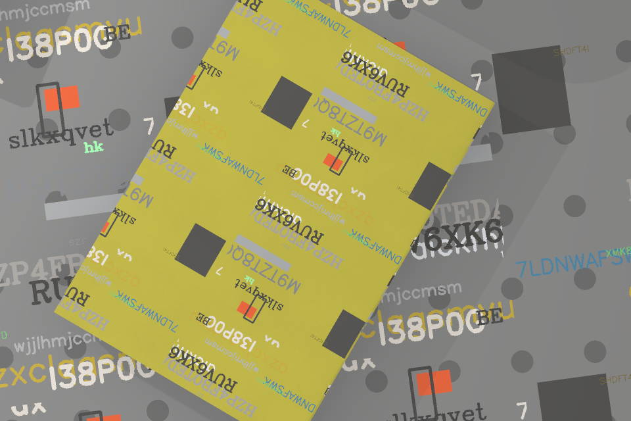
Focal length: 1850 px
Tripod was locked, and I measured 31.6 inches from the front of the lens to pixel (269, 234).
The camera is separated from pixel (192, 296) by 31.6 inches.
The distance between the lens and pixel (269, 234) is 31.6 inches.
